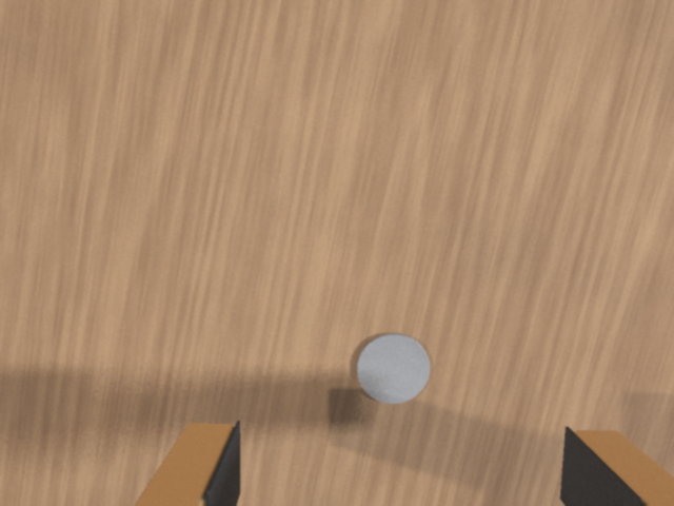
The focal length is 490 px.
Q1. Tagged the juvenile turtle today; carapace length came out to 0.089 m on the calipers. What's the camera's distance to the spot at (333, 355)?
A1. 0.15 m

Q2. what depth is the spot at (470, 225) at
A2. 0.145 m

